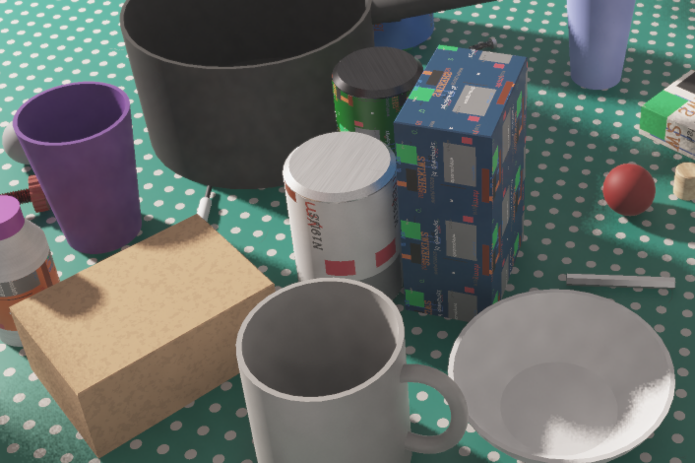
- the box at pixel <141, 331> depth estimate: 64.5 cm
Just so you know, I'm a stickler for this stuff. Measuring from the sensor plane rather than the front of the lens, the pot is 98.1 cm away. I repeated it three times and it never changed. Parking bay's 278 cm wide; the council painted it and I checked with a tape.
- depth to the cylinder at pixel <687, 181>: 82.4 cm
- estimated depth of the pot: 98.1 cm
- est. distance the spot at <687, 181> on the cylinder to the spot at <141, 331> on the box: 41.4 cm
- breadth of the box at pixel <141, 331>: 14.3 cm
